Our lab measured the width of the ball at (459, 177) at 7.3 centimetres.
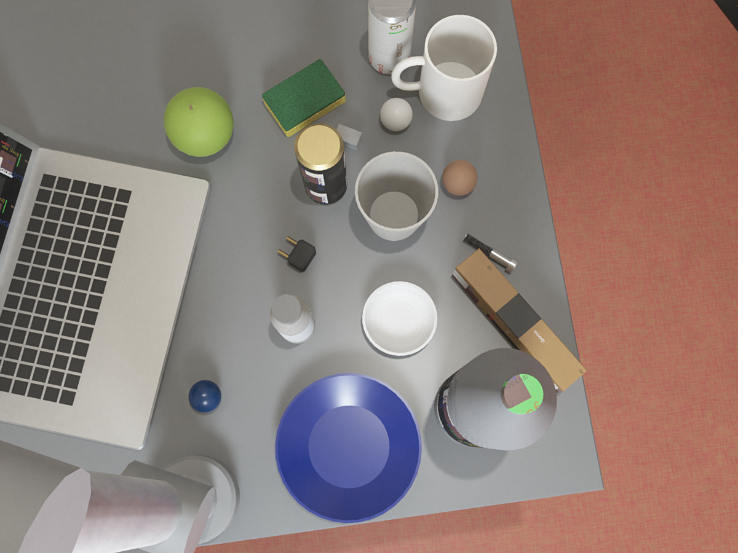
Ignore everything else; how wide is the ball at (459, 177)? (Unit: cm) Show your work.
Real span = 7.3 cm, as given
So the width is 7.3 cm.
